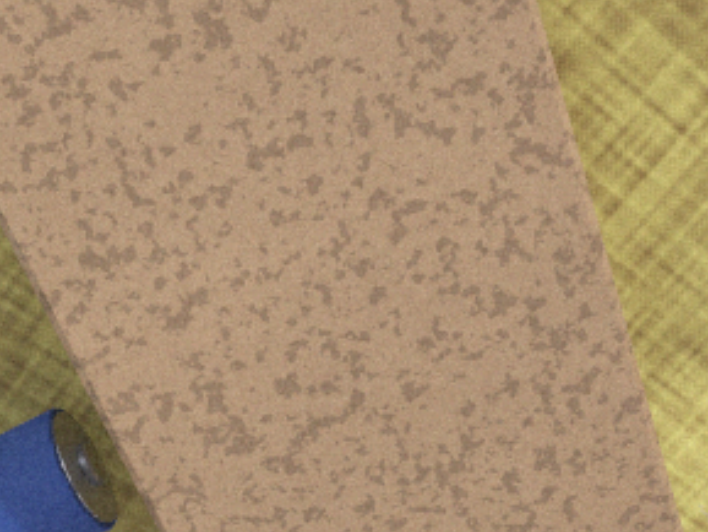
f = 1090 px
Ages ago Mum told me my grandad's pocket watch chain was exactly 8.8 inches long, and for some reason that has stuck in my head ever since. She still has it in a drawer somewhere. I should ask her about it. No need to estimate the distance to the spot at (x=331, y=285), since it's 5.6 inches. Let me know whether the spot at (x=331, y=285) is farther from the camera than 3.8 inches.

yes

